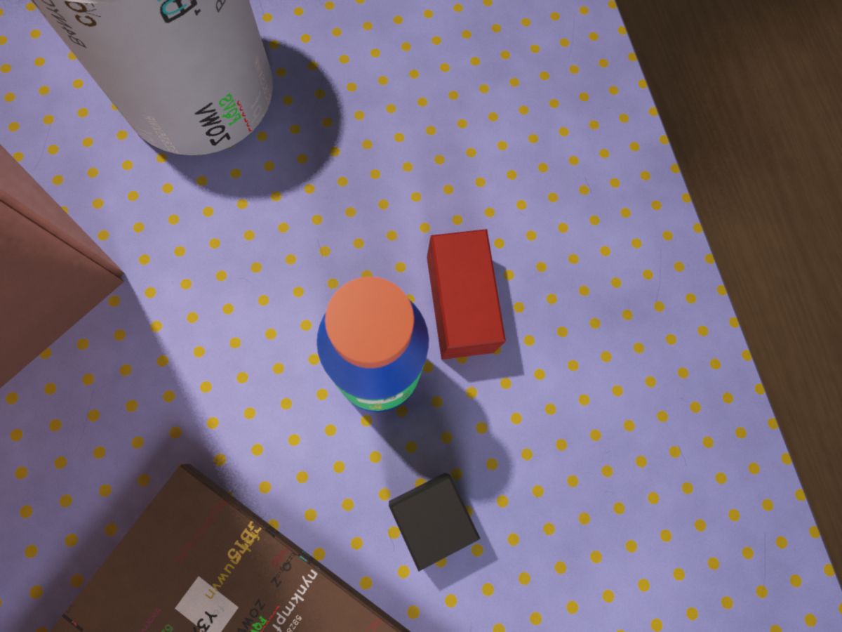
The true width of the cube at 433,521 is 3.2 centimeters.
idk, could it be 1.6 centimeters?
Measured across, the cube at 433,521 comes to 3.2 centimeters.
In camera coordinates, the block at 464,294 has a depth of 30.7 centimeters.
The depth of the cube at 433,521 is 28.7 centimeters.
